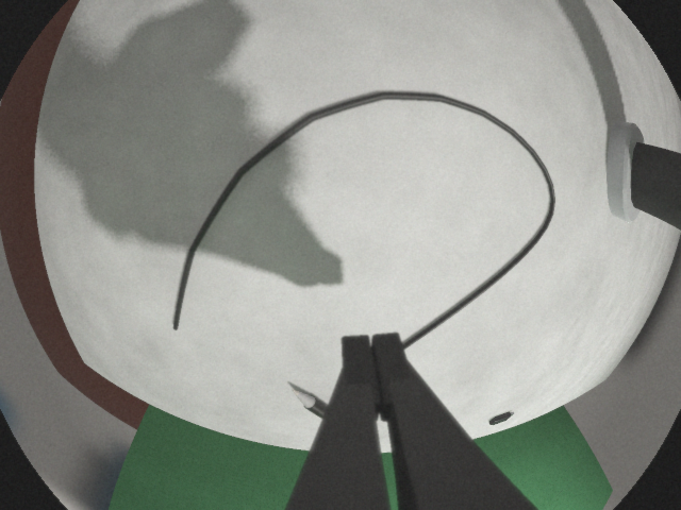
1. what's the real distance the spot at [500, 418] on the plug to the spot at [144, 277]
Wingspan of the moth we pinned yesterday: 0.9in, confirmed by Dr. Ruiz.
around 15.6in
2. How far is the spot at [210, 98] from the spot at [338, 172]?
around 2.5in
